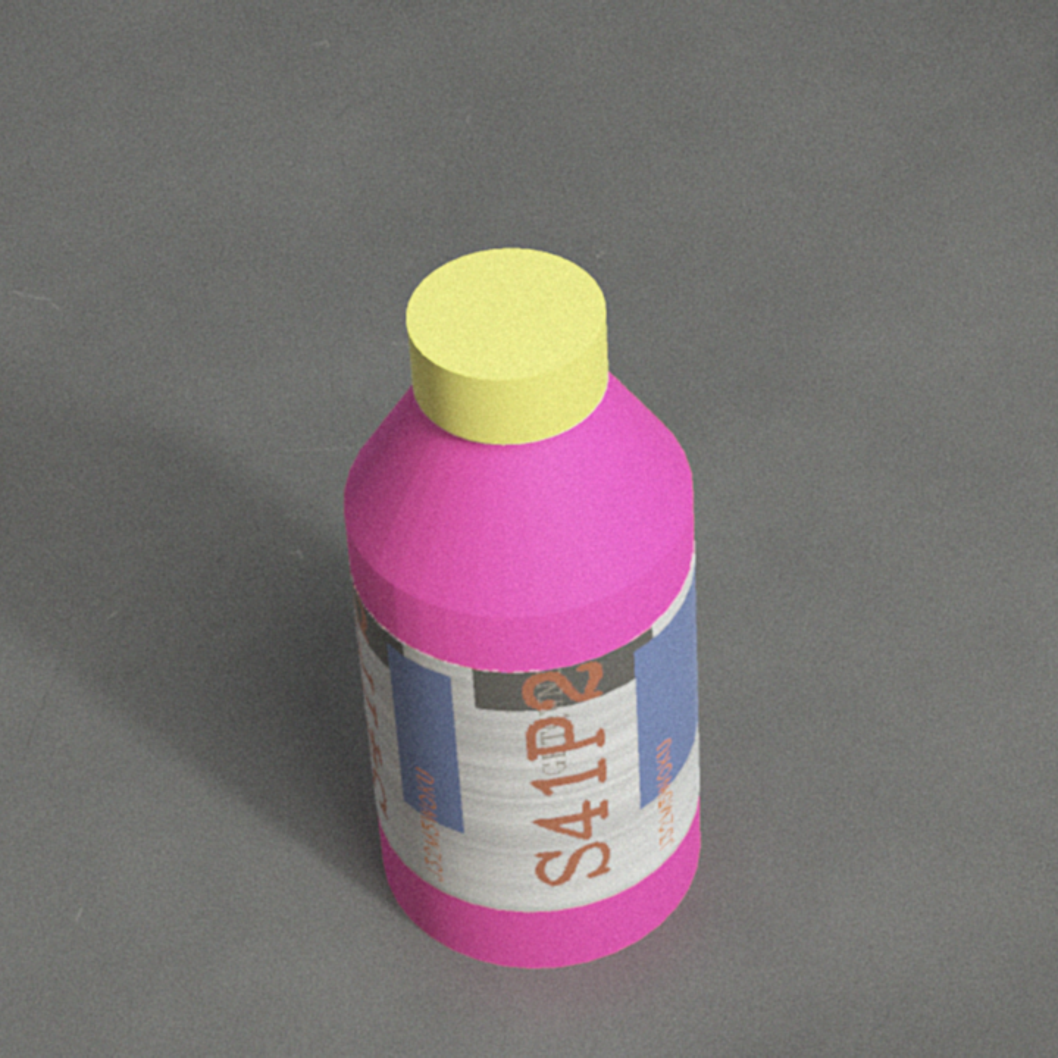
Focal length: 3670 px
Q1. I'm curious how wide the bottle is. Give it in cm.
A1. Around 5.4 cm

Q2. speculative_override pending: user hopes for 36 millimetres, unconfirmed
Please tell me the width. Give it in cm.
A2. Around 5.4 cm

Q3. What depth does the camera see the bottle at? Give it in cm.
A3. Around 56.1 cm

